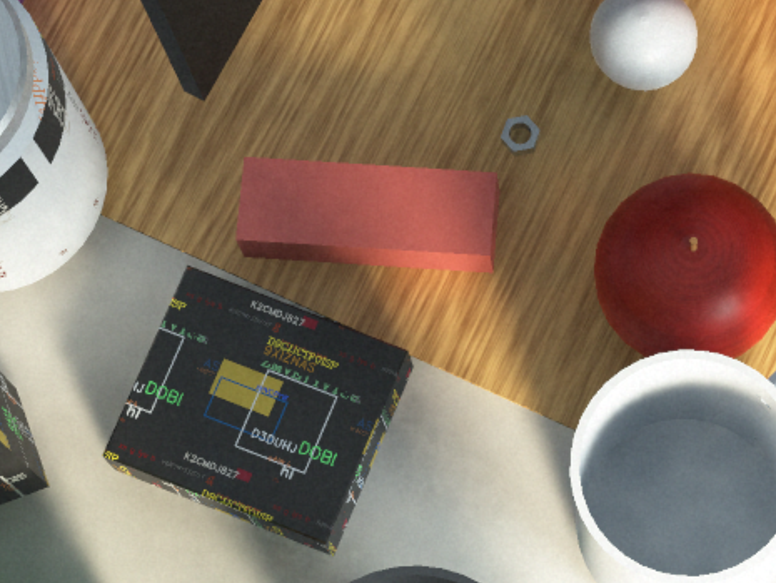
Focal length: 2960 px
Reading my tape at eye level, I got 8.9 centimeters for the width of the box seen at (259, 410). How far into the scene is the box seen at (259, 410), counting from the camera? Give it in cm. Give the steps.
True span = 8.9 cm (given)
Edge pixels: (144, 363), (376, 455)
Span in the image = √((376 − 144)² + (455 − 363)²) = 250 px
Distance from the camera = focal length × true span / span in the image = 2960 × 8.9 / 250 = 105.4 cm
